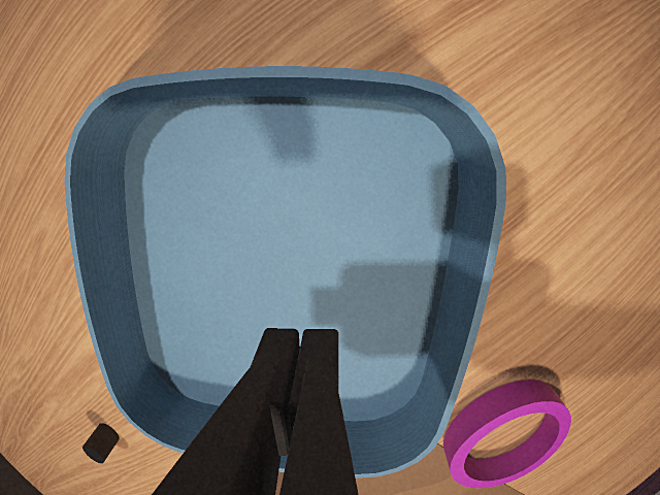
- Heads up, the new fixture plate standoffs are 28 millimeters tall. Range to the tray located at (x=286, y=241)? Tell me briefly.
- The distance between the lens and the tray located at (x=286, y=241) is 164 millimeters.
